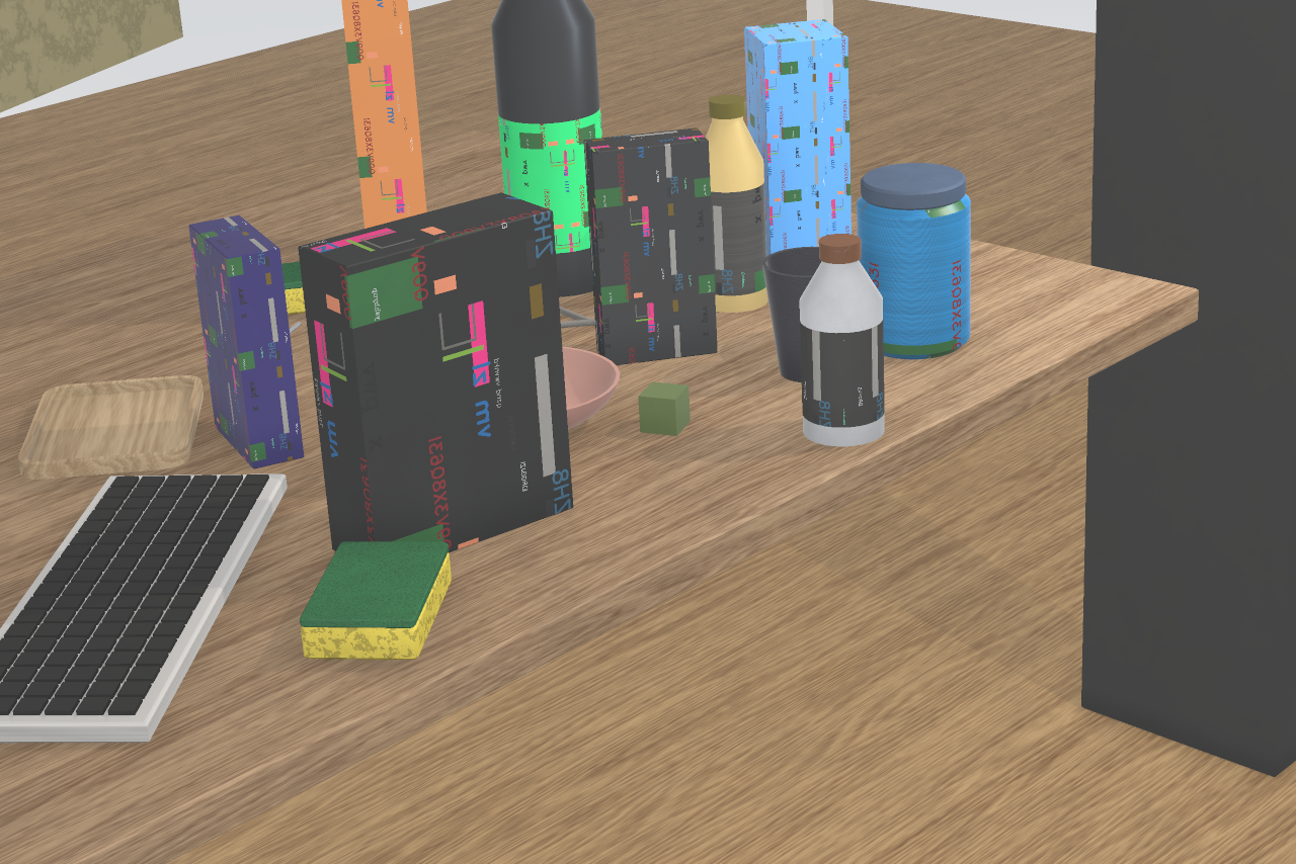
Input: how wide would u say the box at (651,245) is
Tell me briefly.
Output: 0.1 meters or so.
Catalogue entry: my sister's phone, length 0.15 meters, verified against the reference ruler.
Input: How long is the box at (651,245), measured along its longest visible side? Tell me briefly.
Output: That's around 0.18 meters.
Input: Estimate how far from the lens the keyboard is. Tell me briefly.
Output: 1.51 meters from the camera.
